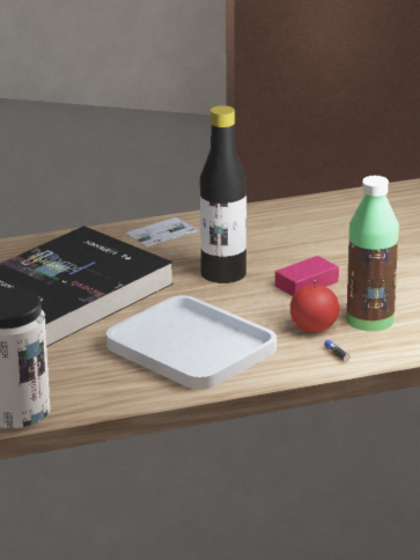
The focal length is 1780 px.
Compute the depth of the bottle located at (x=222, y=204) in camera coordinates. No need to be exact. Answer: 2.3 m
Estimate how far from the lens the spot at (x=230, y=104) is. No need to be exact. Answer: 4 m
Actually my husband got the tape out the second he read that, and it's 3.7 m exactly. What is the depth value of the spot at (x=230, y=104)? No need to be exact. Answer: 3.7 m
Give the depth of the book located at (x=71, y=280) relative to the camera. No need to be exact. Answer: 2.1 m
